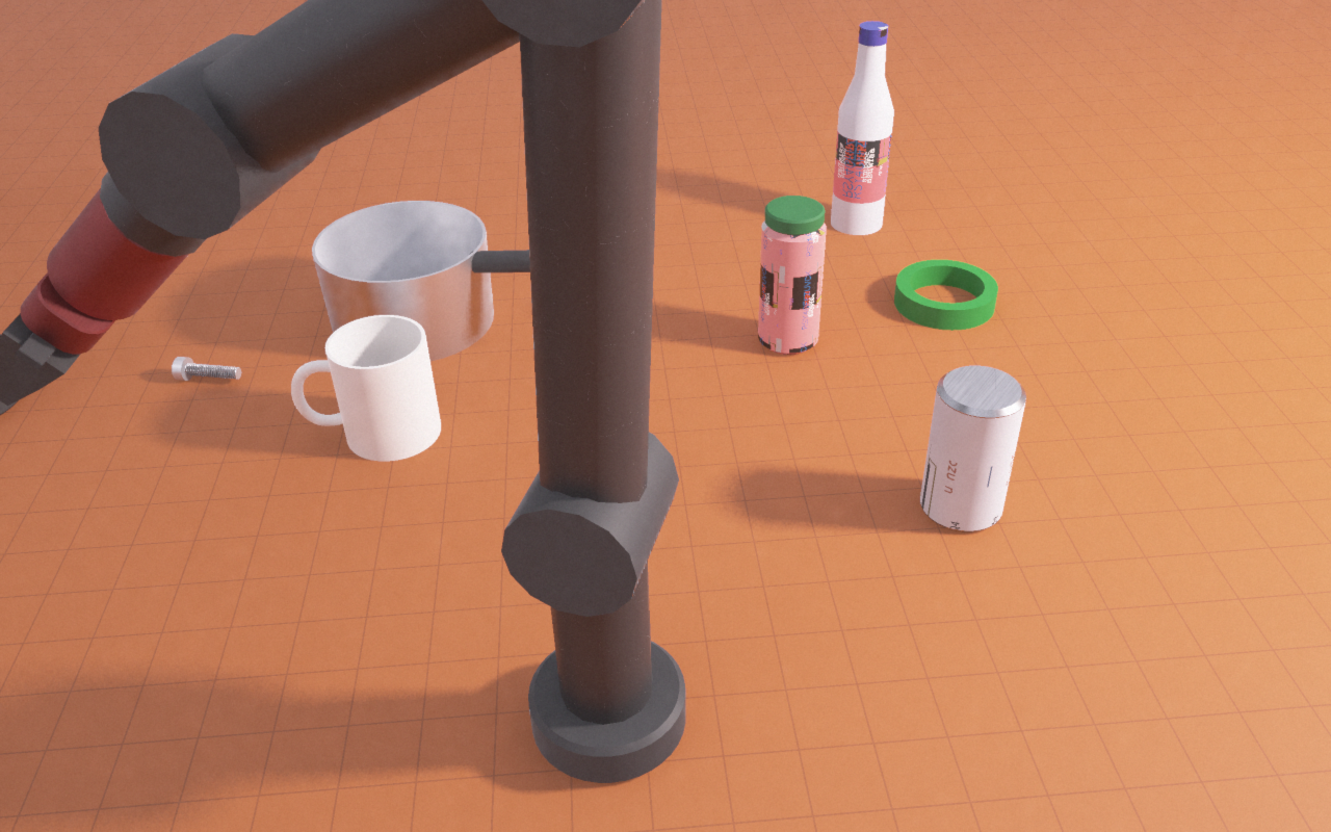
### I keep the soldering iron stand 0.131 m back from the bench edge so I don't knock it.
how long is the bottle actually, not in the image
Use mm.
236 millimetres end to end.

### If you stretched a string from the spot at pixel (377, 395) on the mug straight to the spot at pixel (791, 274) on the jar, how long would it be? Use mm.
Straight line: 391 millimetres.

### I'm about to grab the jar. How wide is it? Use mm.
57 millimetres wide.

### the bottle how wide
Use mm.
Approximately 58 millimetres.

